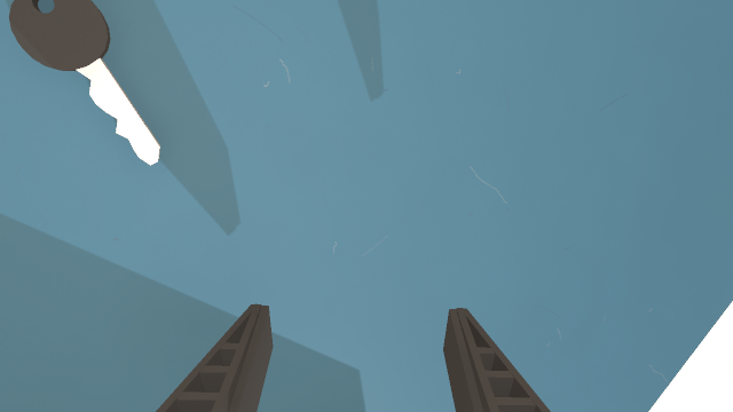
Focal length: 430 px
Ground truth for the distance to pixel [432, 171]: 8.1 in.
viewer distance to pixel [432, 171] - 8.1 in
